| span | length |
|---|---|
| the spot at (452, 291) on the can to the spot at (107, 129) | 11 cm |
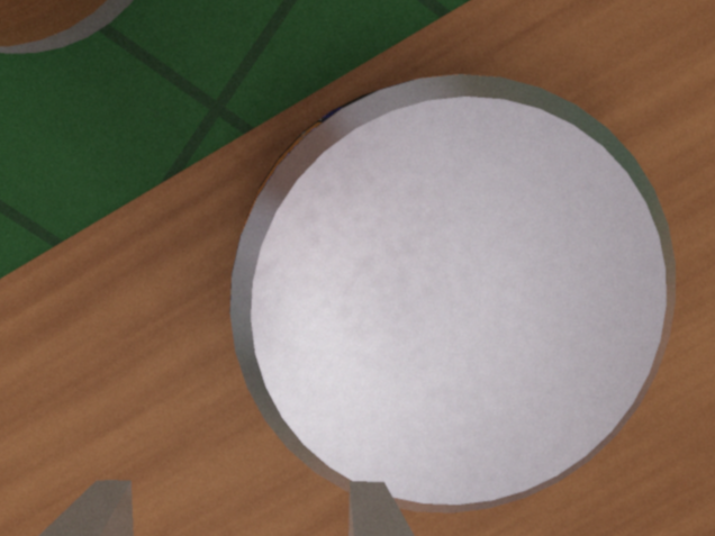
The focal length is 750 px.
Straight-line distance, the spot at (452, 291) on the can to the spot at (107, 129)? 11 cm.
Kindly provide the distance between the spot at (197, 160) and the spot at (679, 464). 18 cm.
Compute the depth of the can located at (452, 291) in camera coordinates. 18 cm.
